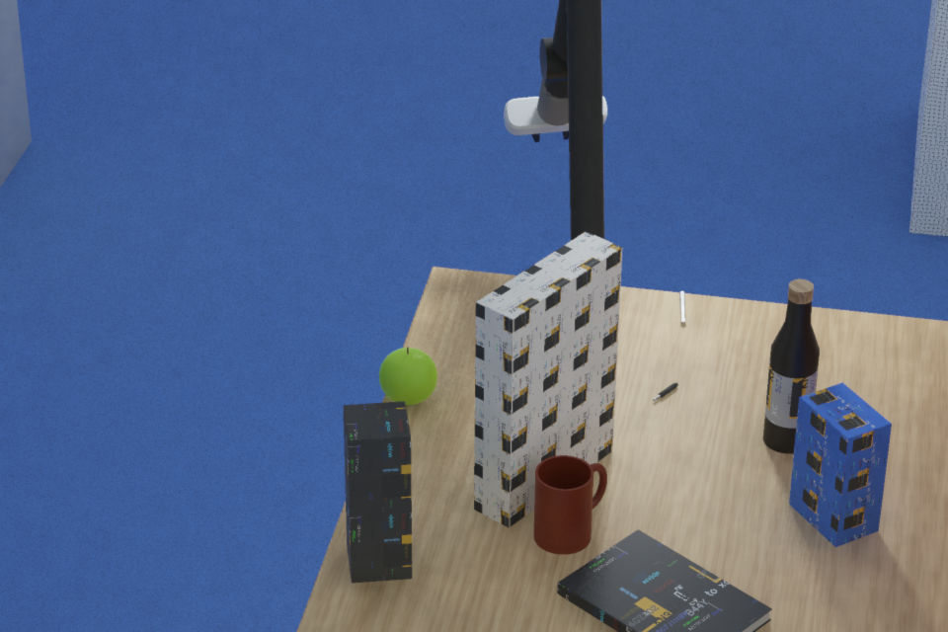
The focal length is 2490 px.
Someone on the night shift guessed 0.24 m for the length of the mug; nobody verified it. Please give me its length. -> 0.11 m
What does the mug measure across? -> 0.07 m
